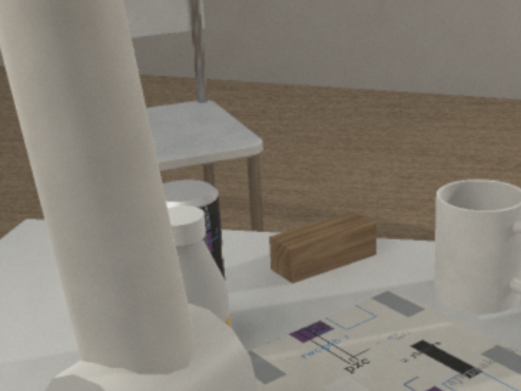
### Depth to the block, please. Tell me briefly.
About 805 mm from the camera.

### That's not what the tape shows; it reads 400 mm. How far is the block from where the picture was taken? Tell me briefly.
400 mm from the camera.

